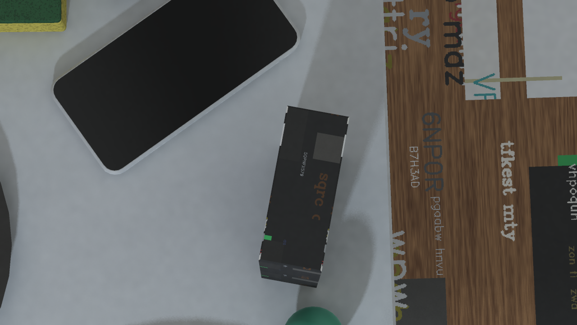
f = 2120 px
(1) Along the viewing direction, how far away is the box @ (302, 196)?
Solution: 1.2 m
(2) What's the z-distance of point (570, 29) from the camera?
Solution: 2.1 m
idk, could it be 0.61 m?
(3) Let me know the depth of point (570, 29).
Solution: 2.1 m
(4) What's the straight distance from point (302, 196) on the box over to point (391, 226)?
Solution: 0.19 m
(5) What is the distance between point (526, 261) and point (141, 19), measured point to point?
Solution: 0.79 m
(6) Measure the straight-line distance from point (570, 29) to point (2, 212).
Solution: 0.89 m
